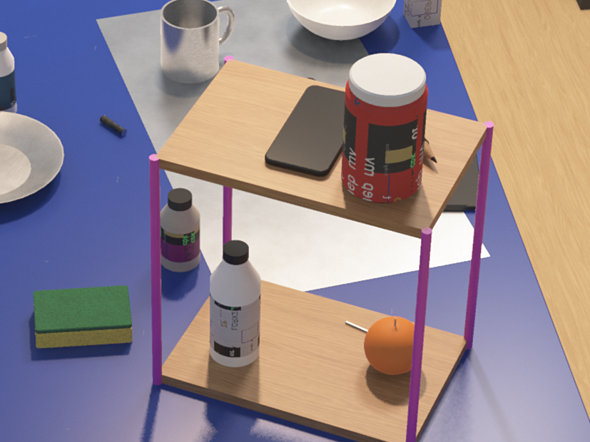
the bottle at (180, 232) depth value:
291 cm.
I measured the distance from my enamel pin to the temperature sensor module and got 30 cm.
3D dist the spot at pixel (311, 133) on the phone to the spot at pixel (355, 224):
43 cm.
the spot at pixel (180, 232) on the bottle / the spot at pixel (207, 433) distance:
30 cm.
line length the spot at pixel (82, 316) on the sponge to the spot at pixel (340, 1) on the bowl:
79 cm.
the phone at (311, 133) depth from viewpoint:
262 cm.
